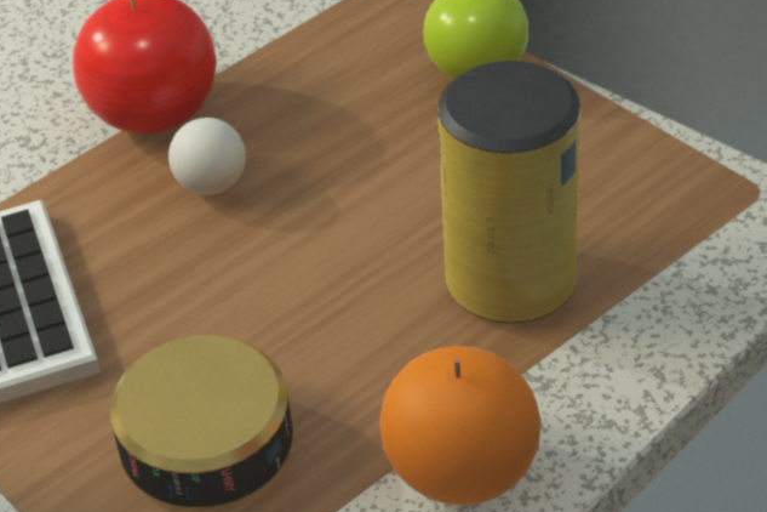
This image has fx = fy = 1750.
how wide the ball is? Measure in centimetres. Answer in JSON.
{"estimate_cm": 4.1}
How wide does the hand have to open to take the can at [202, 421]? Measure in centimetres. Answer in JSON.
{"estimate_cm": 8.3}
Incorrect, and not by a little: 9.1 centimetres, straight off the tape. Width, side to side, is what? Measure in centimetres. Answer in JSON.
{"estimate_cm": 9.1}
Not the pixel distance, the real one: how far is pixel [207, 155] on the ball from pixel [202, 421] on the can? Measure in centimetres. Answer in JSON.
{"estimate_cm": 20.7}
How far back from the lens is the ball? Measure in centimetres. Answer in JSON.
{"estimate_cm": 105.1}
